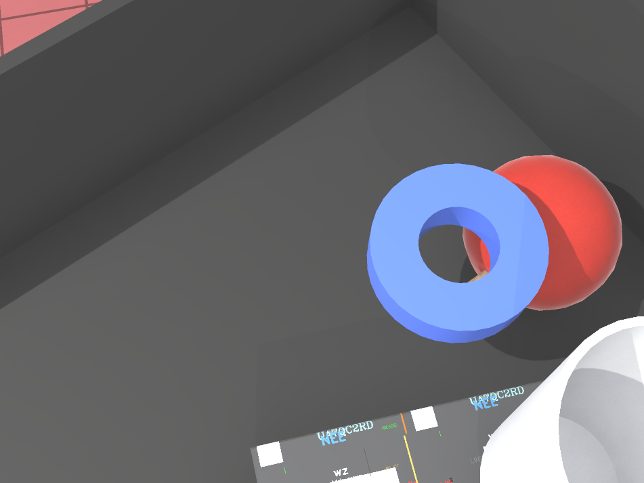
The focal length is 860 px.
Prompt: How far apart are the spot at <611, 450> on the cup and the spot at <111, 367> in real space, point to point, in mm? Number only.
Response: 223

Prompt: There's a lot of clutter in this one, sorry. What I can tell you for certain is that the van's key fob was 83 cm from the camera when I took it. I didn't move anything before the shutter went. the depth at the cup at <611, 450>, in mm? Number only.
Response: 342

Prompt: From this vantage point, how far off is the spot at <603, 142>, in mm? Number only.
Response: 410

